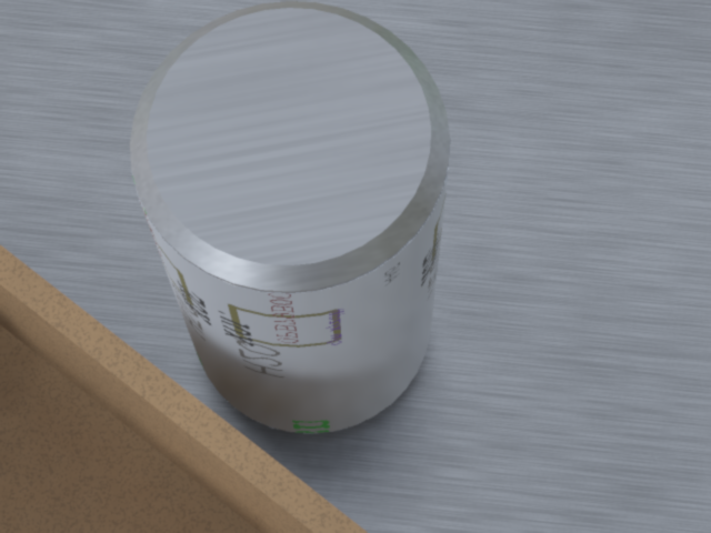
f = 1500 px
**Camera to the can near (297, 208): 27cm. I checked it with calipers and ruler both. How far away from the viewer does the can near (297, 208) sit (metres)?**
0.27 m

